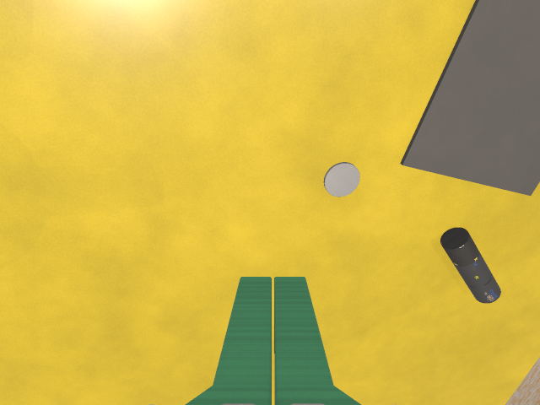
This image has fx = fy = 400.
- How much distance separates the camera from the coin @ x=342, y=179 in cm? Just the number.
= 23.3
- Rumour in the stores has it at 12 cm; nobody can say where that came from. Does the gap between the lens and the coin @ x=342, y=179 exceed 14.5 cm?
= yep
